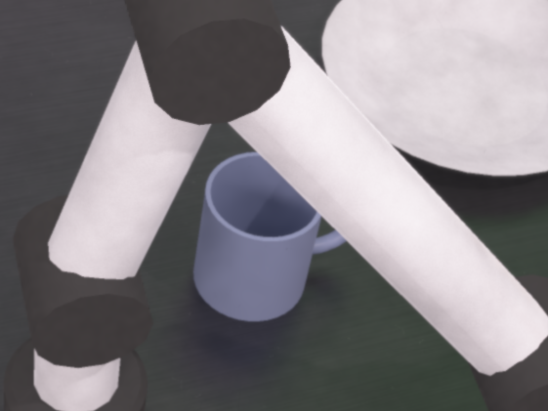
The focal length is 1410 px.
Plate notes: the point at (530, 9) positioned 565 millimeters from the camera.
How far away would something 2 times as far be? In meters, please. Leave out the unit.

1.13

